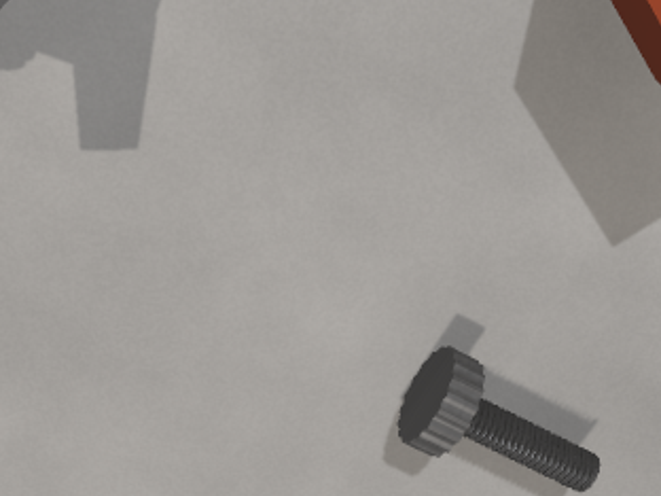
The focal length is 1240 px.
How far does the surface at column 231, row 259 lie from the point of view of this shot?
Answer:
It's about 8.6 inches away.
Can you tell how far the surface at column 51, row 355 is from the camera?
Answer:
Approximately 8.8 inches.
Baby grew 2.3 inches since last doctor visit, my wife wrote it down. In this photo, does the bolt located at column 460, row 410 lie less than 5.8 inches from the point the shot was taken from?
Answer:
Nope.
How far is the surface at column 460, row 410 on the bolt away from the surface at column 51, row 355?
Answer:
Estimated: 2.9 inches.
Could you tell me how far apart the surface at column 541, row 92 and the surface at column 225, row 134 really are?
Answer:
My estimate is 2.1 inches.
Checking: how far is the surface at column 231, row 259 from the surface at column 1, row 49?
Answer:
About 2.1 inches apart.
